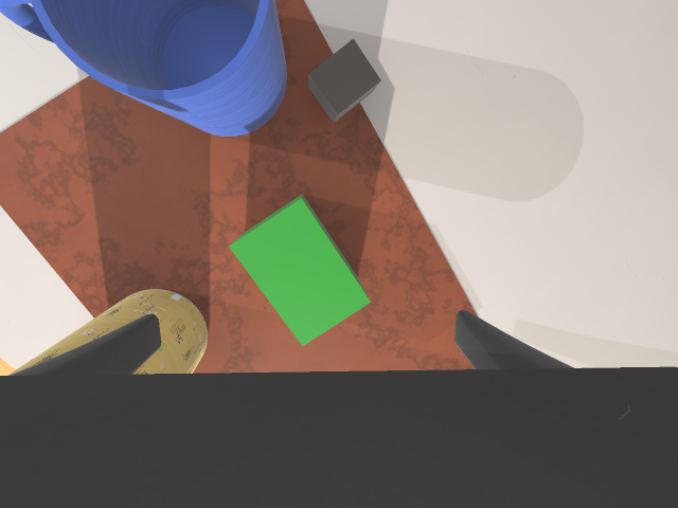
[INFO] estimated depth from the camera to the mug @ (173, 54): 22.1 centimetres.
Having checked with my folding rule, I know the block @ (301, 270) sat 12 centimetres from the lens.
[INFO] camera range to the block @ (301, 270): 12 centimetres.
